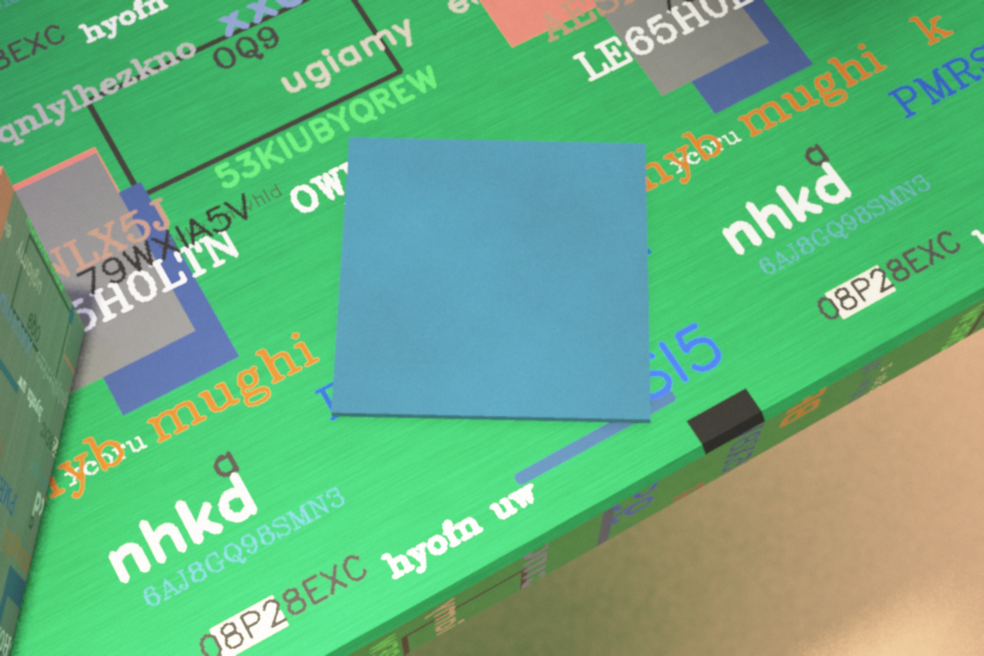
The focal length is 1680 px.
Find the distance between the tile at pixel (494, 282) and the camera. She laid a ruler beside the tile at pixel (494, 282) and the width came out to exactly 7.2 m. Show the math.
7.2 m can't be right, so I'll go by the picture.
Real size ≈ 7.2 cm
Endpoints: (340, 276), (646, 283)
Size in the image = √((646 − 340)² + (283 − 276)²) = 306 px
Depth = focal length × real size / size in the image = 1680 × 7.2 / 306 = 39.5 cm
